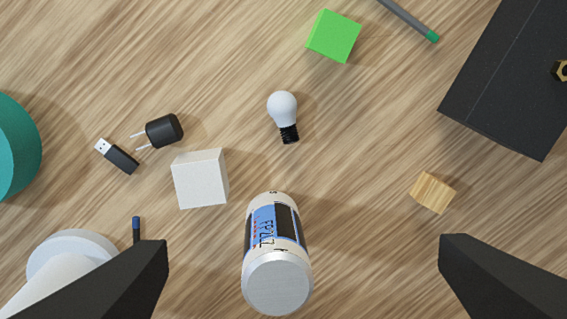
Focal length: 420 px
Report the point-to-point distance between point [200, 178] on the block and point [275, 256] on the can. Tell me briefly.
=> Estimated: 0.114 m.
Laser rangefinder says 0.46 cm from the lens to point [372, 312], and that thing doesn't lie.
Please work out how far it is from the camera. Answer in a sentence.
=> About 0.464 m, going by the photo. Is 0.46 cm a typo?
